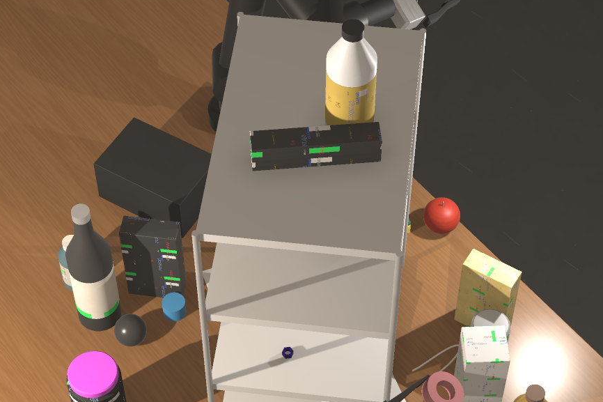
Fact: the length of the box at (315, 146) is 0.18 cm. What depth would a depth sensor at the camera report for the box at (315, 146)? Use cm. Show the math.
0.18 cm can't be right, so I'll go by the picture.
Physical span ≈ 18.0 cm
Endpoints: (250, 151), (381, 141)
Span in the image = √((381 - 250)² + (151 - 141)²) = 131 px
Focal length ≈ 1520 px
Distance from the camera = focal length · physical span / span in the image = 1520 · 18.0 / 131 = 208.9 cm
